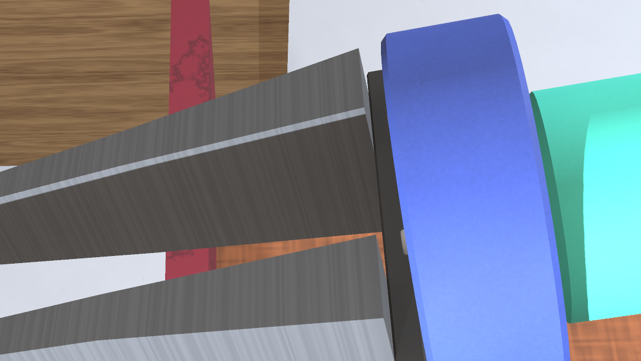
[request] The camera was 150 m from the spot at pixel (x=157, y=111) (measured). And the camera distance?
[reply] 150 m can't be right. It looks like about 154.9 cm.
